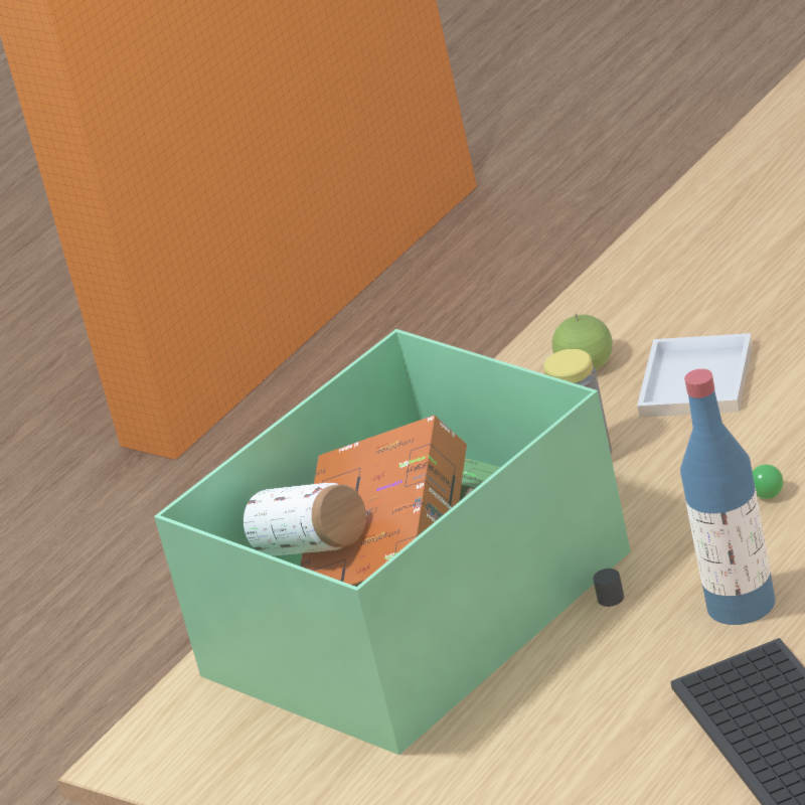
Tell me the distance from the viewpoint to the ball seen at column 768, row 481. 4.3 meters.
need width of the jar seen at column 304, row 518 0.07 meters.
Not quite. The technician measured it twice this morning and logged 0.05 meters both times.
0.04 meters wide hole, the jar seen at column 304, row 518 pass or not No.
